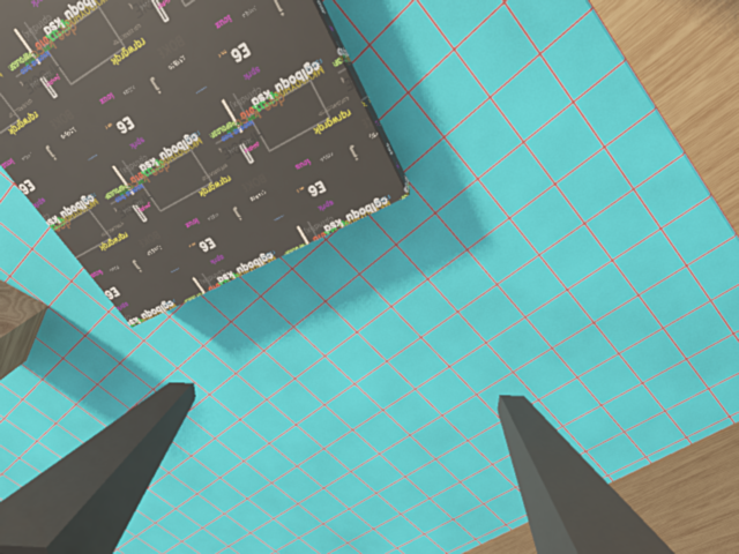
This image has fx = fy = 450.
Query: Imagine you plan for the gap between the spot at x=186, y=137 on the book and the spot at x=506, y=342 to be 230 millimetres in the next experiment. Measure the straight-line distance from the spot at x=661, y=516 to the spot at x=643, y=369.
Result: Going straight from the spot at x=661, y=516 to the spot at x=643, y=369 covers 1591 millimetres.
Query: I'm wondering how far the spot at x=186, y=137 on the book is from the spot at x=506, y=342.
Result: Measured point to point, the spot at x=186, y=137 on the book and the spot at x=506, y=342 are 191 millimetres apart.
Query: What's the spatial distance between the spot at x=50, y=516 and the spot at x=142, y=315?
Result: Taking depth into account, the spot at x=50, y=516 and the spot at x=142, y=315 are 168 millimetres apart.
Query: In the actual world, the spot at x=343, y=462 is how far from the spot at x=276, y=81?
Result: A string stretched from the spot at x=343, y=462 to the spot at x=276, y=81 would measure 234 millimetres.
